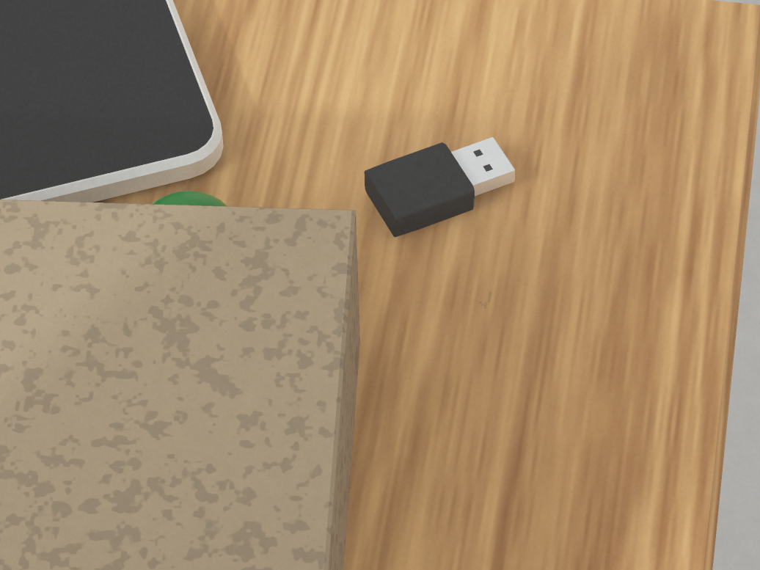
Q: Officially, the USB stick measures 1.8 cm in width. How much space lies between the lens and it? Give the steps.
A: Physical size = 1.8 cm (given)
Opposite edges: (428, 147), (453, 216)
Size in the image = sqrt((453 - 428)**2 + (216 - 147)**2) = 73 px
Focal length ~ 2890 px
Depth = focal length * physical size / size in the image = 2890 * 1.8 / 73 = 71.3 cm
